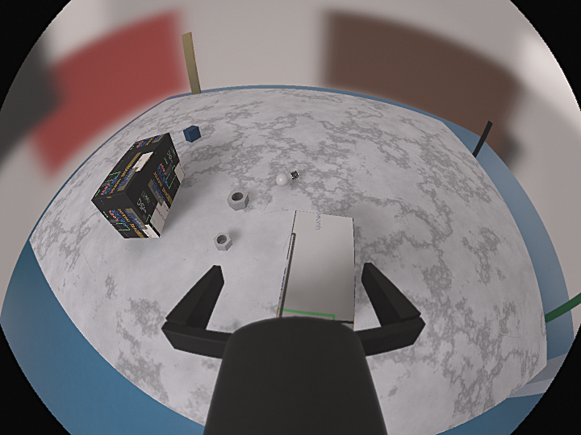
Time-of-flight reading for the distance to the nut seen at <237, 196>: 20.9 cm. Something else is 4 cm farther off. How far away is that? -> 24.9 cm
